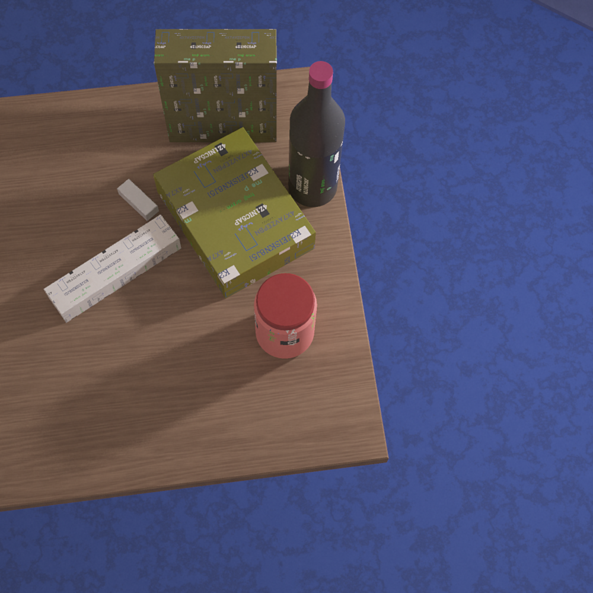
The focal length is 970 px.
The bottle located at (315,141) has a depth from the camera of 1.31 m.
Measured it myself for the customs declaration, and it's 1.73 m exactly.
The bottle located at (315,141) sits 1.73 m from the camera.
